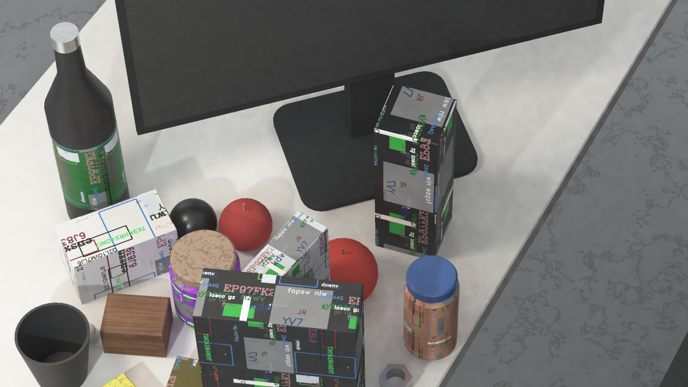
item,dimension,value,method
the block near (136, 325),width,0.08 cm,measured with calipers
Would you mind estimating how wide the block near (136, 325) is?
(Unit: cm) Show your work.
0.08 cm can't be right, so I'll go by the picture.
Distance: about 210.8 cm
Endpoints: (102, 322), (171, 327)
Size in the image = sqrt((171 - 102)^2 + (327 - 322)^2) = 69 px
Focal length: about 1900 px
Physical size = distance * size in the image / focal length = 210.8 * 69 / 1900 = 7.7 cm
